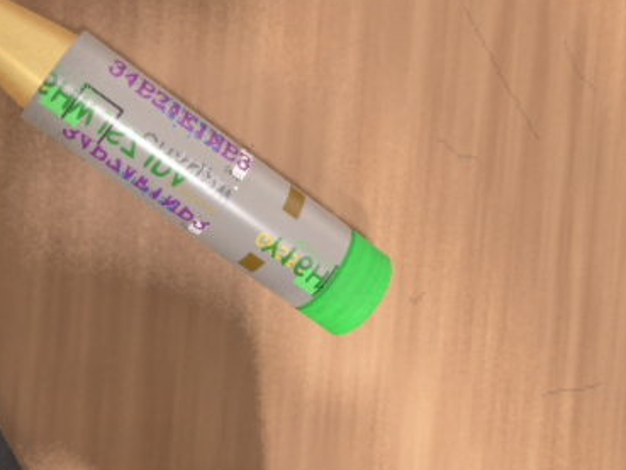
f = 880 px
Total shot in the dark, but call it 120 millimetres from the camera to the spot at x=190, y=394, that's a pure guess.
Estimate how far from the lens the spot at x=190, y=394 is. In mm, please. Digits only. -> 163
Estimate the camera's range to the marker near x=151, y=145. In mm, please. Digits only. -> 141
